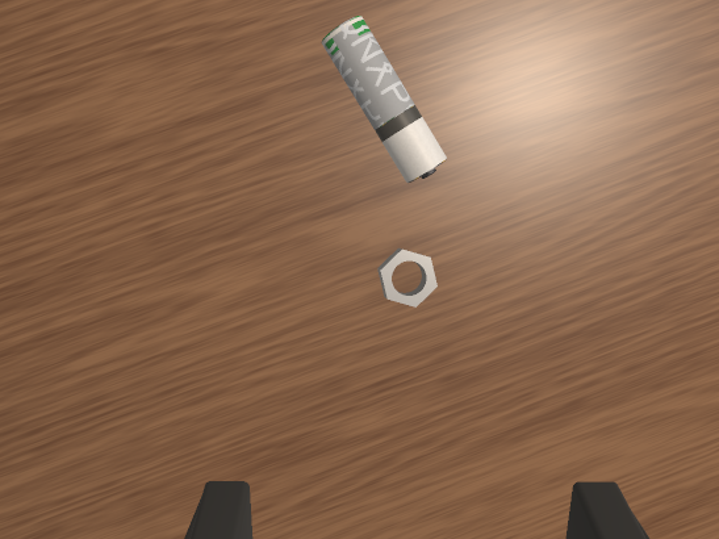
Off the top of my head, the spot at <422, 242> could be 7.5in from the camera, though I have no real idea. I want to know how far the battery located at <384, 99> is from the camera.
8.6in.
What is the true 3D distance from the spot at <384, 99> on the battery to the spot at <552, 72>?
Straight line: 2.3in.
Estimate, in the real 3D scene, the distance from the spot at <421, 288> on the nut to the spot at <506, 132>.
Approximately 2.2in.
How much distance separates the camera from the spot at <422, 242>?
It's about 9.4in away.
